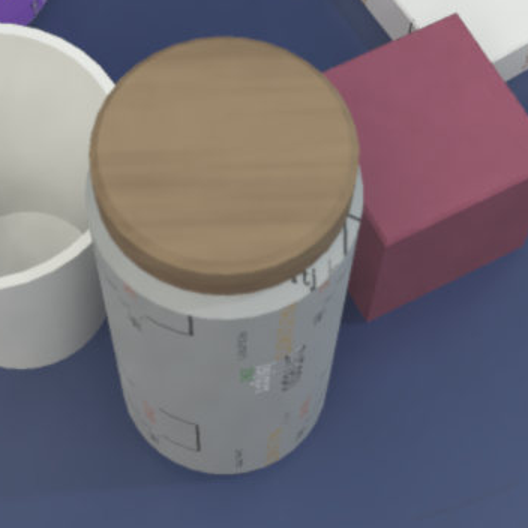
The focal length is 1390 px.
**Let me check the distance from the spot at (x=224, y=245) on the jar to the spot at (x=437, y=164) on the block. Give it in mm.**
126 mm

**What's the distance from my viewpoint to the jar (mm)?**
283 mm

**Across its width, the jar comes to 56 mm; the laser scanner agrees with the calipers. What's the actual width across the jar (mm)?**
56 mm

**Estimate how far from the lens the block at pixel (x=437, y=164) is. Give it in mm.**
386 mm

